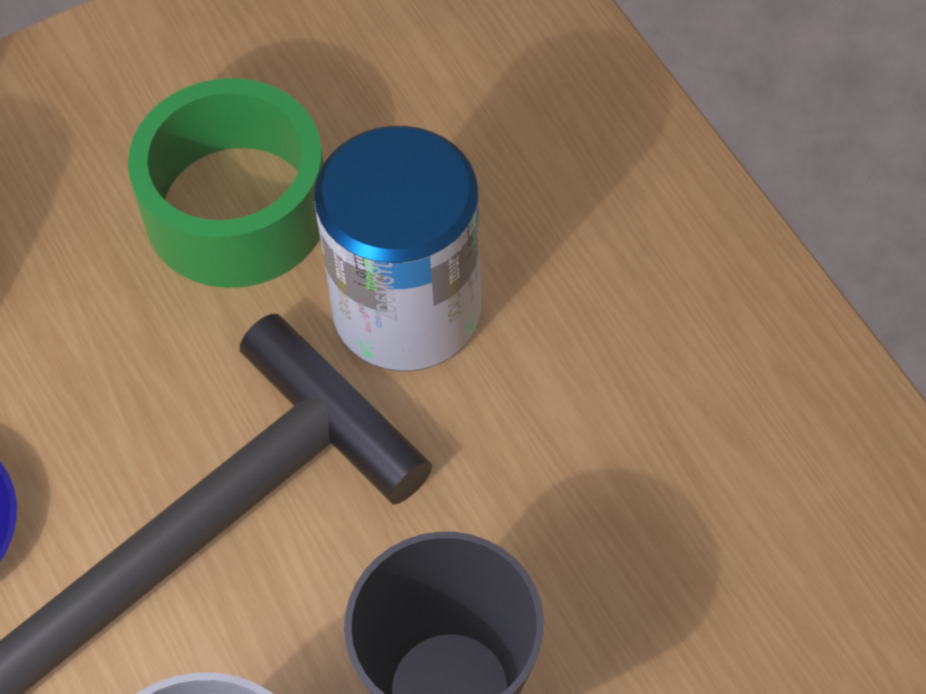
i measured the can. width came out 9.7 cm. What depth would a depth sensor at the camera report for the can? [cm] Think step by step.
Physical size: about 9.7 cm (from the question)
Edge pixels: (324, 260), (478, 236)
Size in pixels = sqrt((478 - 324)^2 + (260 - 236)^2) = 156 px
Focal length: about 1880 px
Depth = focal length * physical size / size in pixels = 1880 * 9.7 / 156 = 116.9 cm
